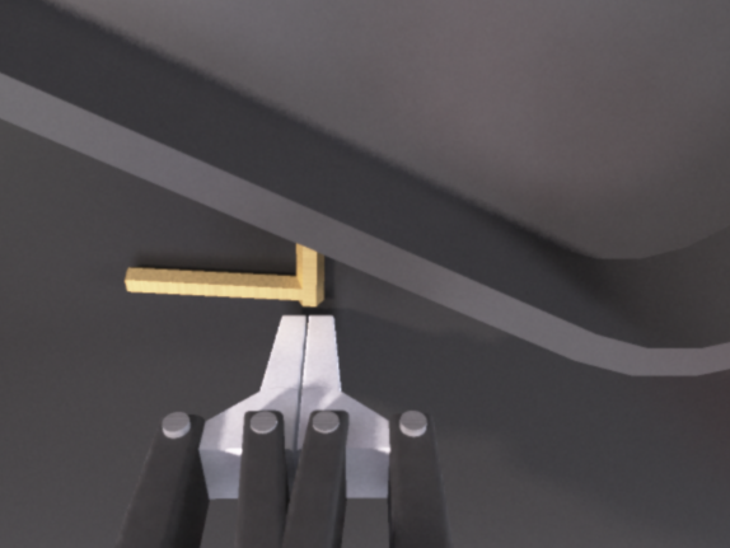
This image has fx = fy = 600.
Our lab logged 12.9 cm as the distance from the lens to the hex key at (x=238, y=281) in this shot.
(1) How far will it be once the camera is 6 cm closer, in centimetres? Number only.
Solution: 6.9
